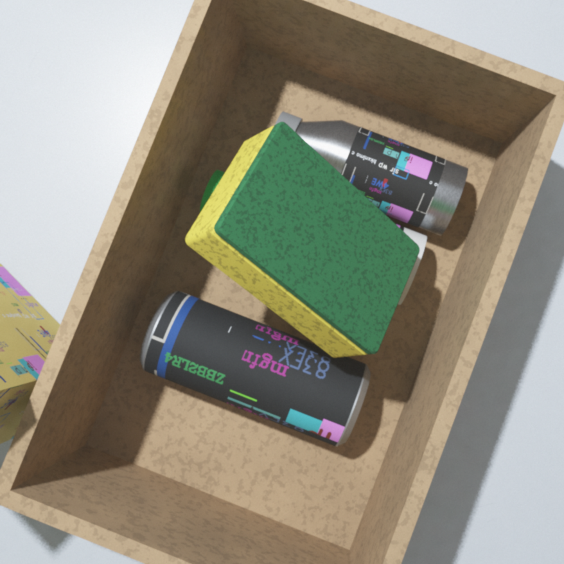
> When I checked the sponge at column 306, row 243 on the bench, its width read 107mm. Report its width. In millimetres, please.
107
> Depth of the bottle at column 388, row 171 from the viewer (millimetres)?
617
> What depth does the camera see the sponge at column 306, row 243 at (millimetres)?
508
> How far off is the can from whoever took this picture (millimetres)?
596
